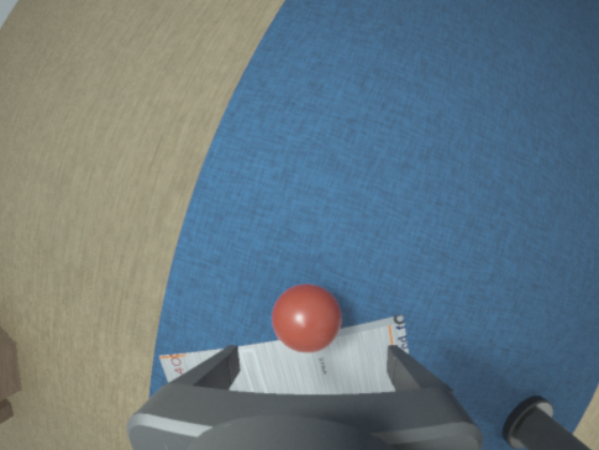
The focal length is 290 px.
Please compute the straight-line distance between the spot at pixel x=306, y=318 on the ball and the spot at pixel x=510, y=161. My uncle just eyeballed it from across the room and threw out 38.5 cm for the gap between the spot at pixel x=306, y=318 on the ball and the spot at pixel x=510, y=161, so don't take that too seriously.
Around 30.8 cm.

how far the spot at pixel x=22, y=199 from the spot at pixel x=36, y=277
Around 53.1 cm.

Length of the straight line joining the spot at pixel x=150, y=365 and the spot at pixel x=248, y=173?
Around 137 cm.

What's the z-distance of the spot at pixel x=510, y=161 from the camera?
Around 29.2 cm.

